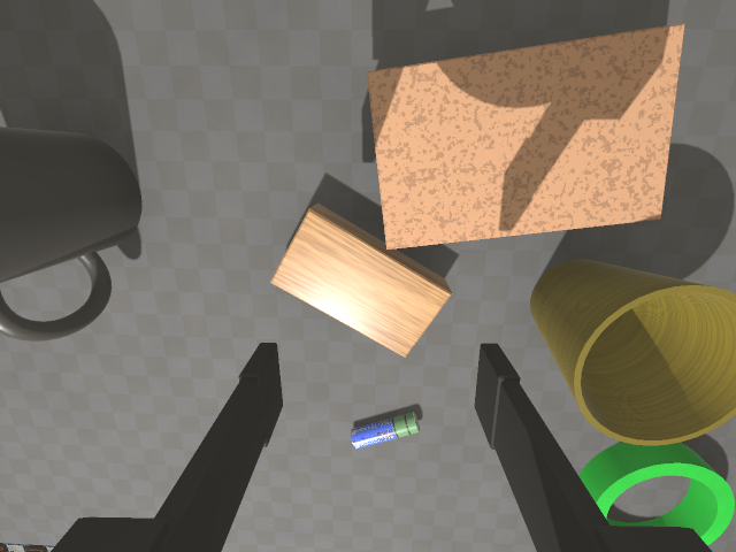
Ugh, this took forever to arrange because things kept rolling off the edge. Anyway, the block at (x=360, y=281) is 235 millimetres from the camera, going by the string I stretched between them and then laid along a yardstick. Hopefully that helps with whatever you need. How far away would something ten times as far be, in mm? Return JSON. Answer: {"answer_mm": 2350}
